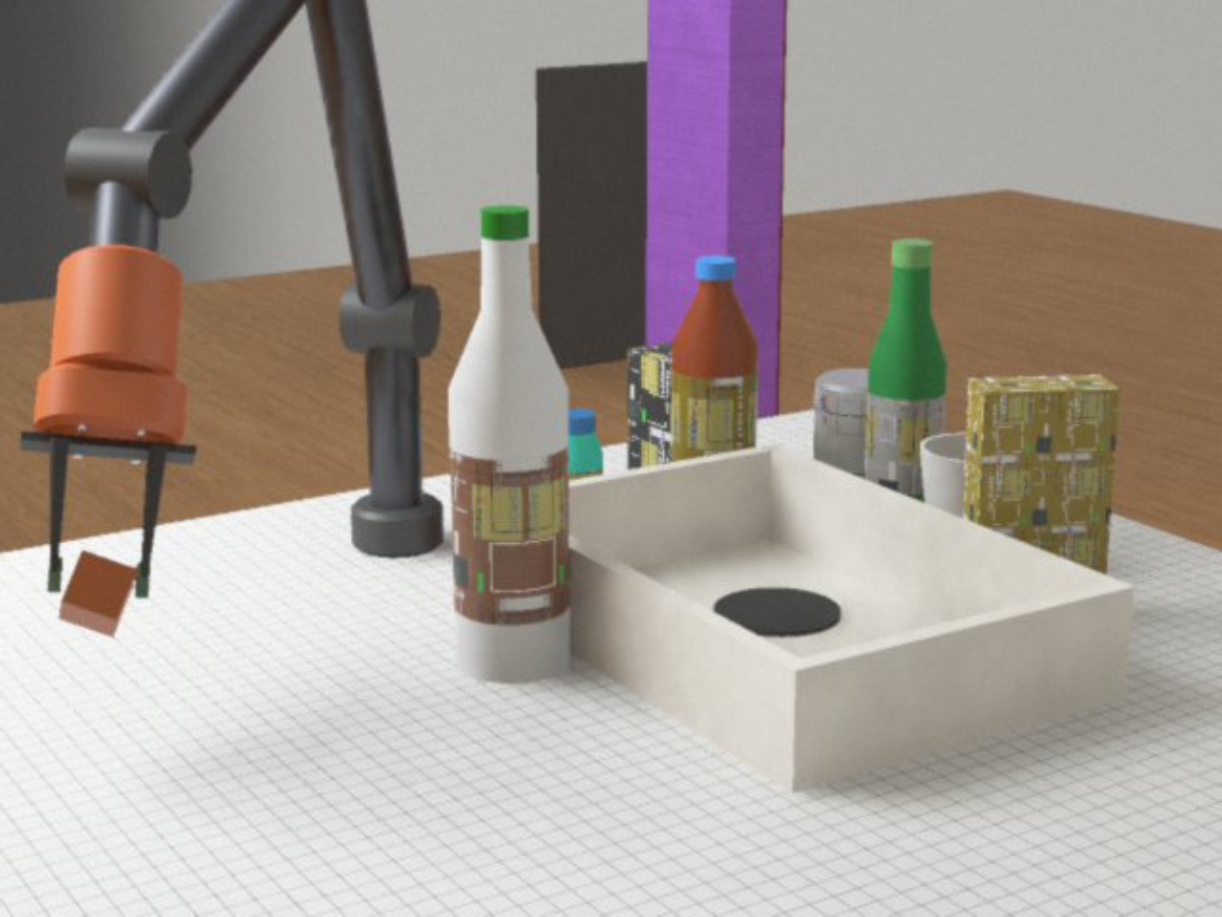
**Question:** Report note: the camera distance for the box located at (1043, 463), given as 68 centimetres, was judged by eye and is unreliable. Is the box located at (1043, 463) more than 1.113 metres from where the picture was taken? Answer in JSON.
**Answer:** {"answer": true}

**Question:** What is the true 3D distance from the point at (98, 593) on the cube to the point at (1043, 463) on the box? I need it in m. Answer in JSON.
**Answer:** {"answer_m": 0.628}

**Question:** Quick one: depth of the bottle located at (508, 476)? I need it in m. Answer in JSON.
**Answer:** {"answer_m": 1.267}

